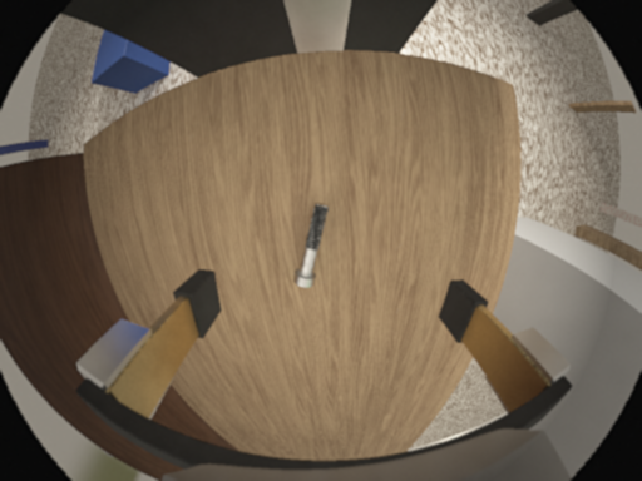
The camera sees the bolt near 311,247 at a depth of 0.22 meters.
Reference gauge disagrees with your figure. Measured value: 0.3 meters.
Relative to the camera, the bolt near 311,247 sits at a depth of 0.3 meters.
